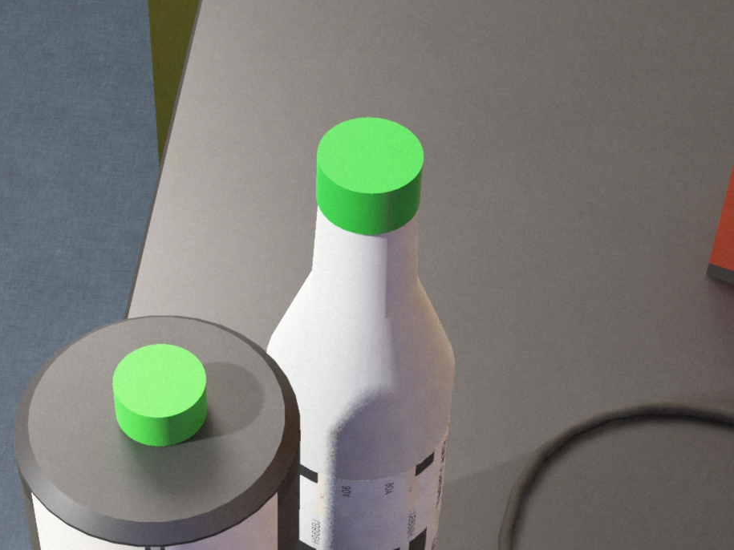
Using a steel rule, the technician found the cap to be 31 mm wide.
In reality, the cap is 31 mm wide.
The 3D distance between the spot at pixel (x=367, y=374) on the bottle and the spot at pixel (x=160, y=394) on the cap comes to 151 mm.
